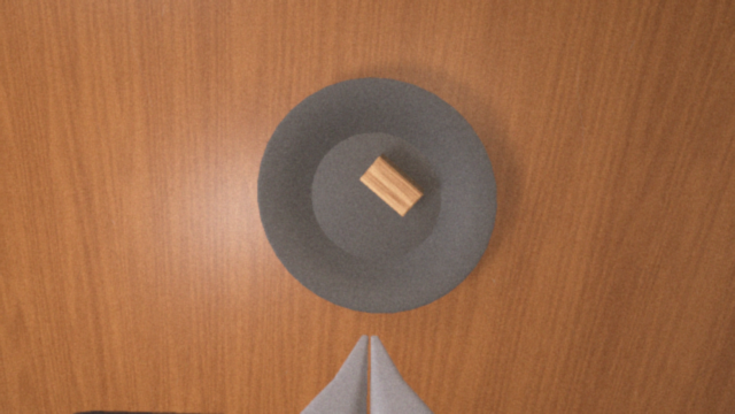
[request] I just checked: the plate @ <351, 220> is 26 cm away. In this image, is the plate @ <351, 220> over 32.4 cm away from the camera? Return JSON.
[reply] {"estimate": false}
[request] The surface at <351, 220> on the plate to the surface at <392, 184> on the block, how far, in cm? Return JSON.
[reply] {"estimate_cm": 4}
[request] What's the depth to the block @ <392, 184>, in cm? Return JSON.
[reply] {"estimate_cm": 23.5}
